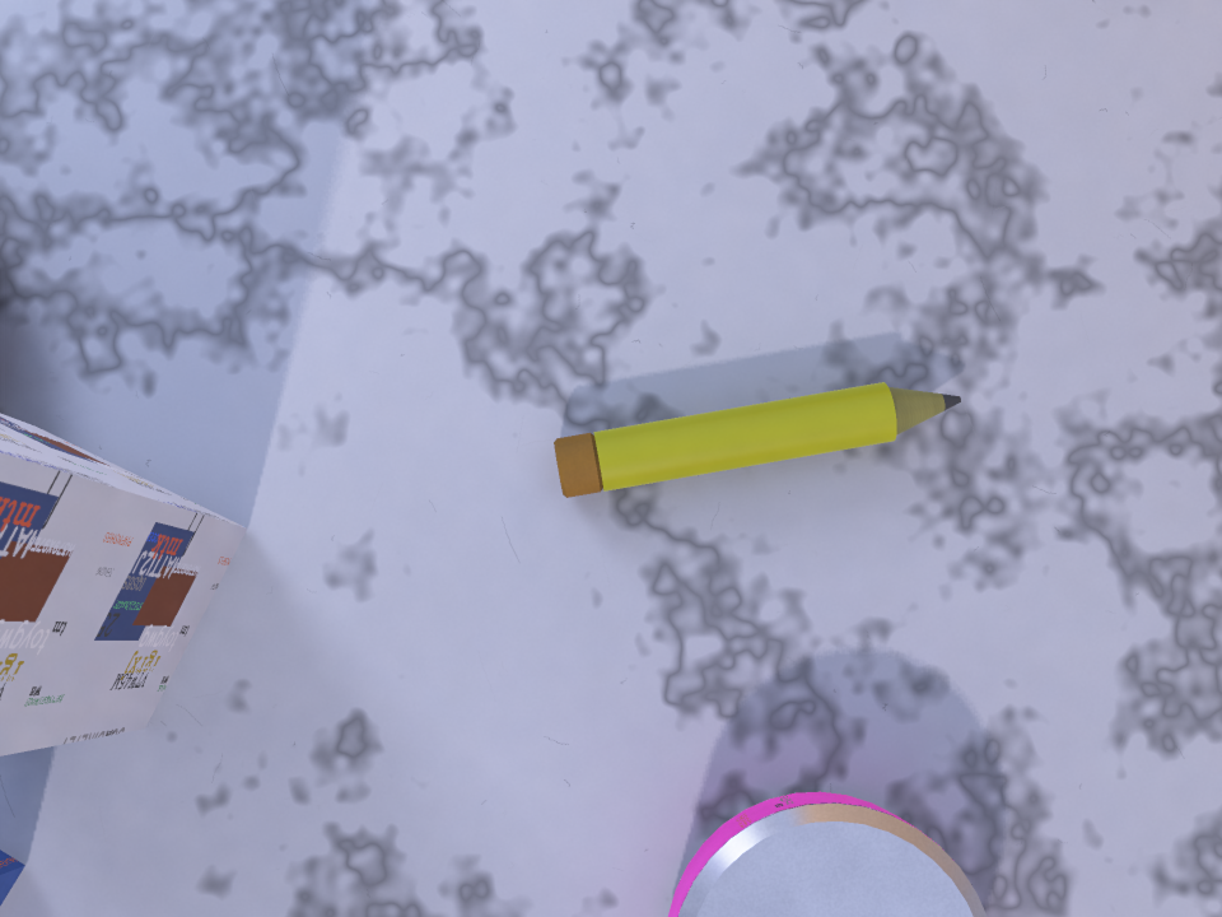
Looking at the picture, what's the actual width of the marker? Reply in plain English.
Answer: The width of the marker is 1.7cm.
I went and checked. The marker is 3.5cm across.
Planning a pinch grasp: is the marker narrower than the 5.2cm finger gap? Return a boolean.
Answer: true
